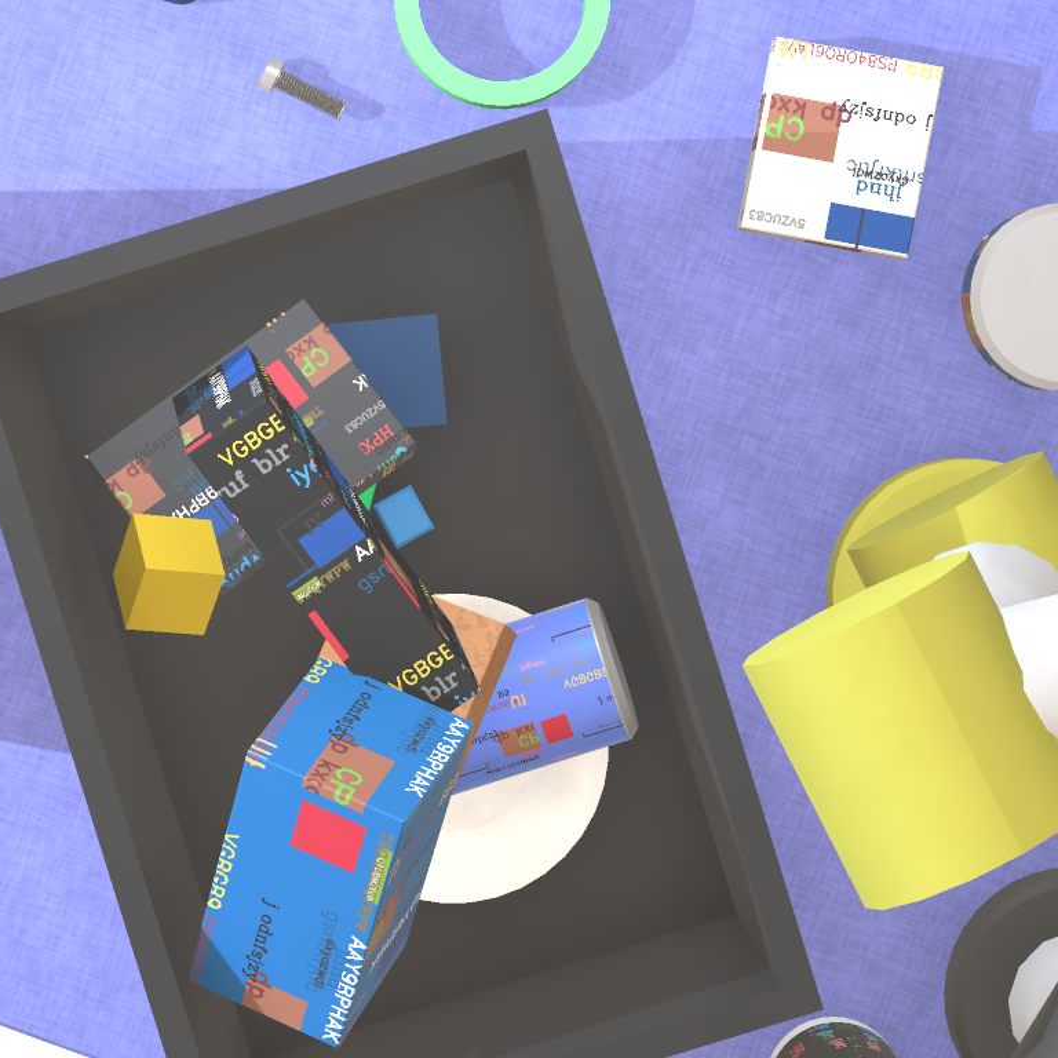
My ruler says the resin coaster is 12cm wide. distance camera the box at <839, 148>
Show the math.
Actual size ≈ 7.8 cm
Edges: (756, 132), (925, 164)
Apparent size = √((925 - 756)² + (164 - 132)²) = 172 px
Focal length ≈ 3790 px
Depth = focal length · actual size / apparent size = 3790 · 7.8 / 172 = 171.9 cm
